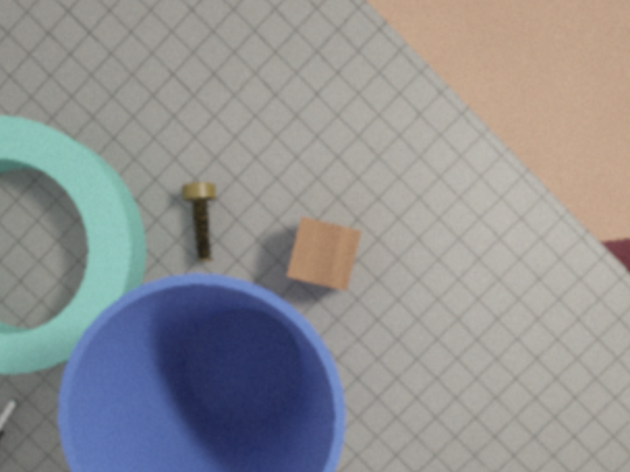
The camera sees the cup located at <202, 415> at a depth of 10 inches.
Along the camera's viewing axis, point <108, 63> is 11 inches out.
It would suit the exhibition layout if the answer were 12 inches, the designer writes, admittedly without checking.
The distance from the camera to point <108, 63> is 11 inches.
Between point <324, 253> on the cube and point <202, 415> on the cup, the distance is 4 inches.
